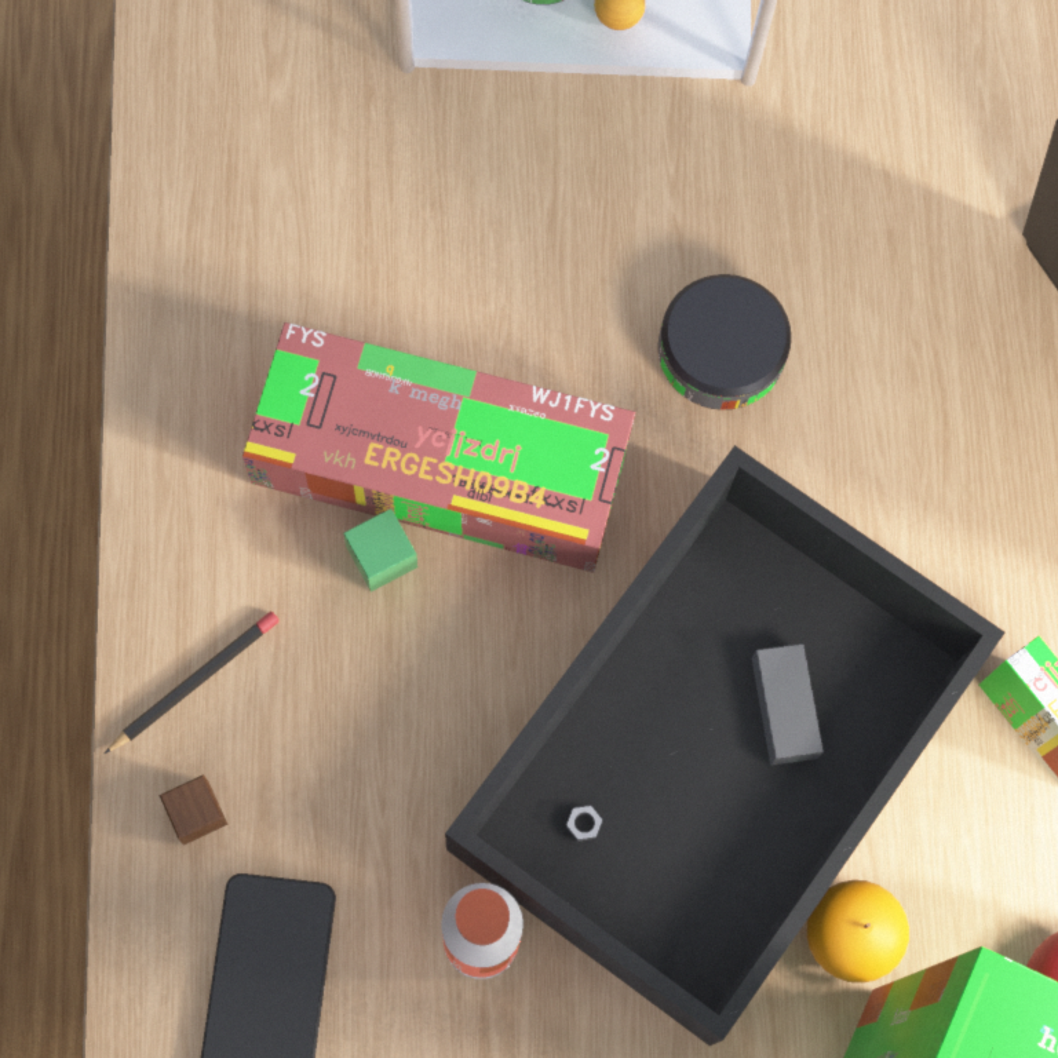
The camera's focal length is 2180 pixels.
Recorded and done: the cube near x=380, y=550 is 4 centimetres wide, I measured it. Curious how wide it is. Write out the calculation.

Real span = 4.0 cm (your figure)
No estimate is needed, so the answer is 4.0 cm.
